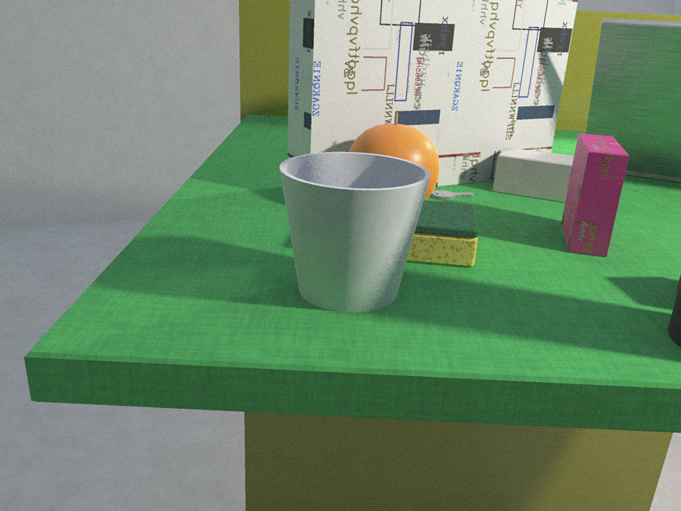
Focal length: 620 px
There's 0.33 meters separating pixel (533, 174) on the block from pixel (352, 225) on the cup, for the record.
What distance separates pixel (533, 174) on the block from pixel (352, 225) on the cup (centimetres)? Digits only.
33
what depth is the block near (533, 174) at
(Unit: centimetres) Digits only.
60.7
